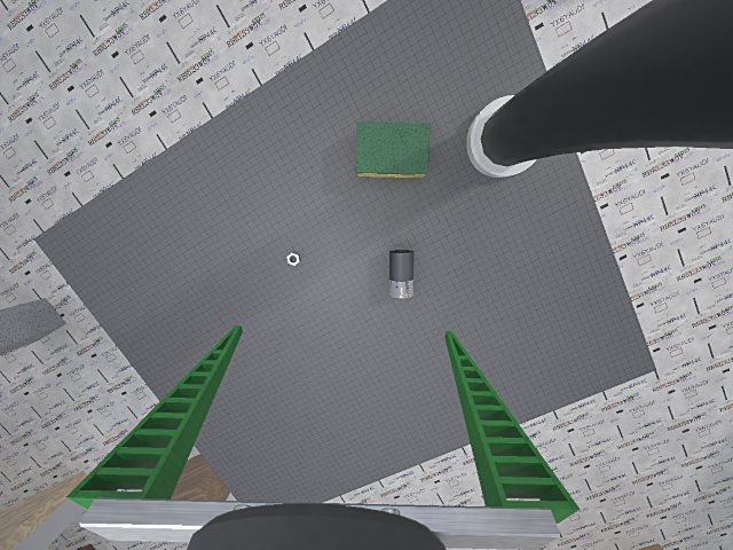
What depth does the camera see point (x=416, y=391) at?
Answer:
The distance between the lens and point (x=416, y=391) is 0.443 m.
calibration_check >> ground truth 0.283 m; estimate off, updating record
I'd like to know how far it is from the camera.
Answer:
Point (x=416, y=391) sits 0.283 m from the camera.
